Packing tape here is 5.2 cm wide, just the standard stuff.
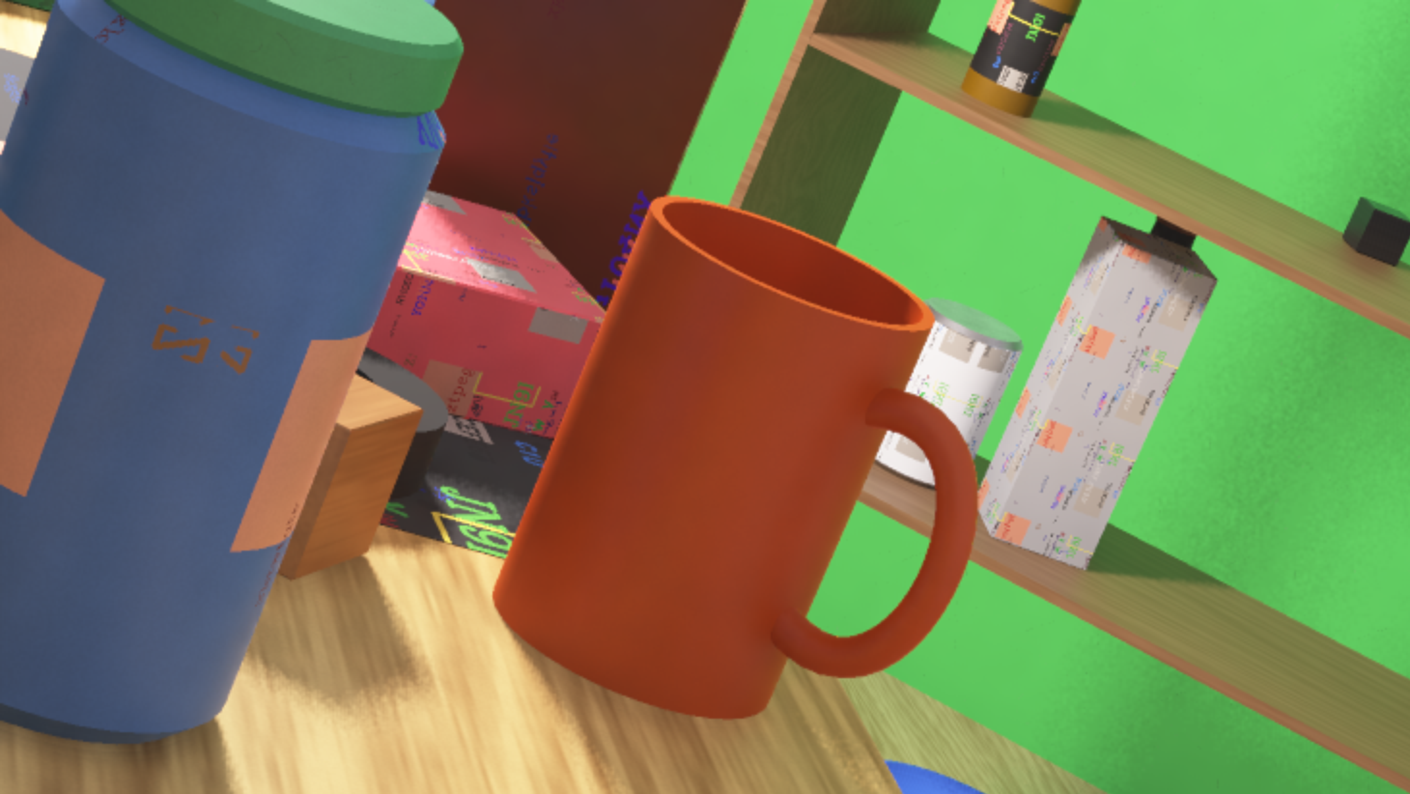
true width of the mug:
10.2 cm
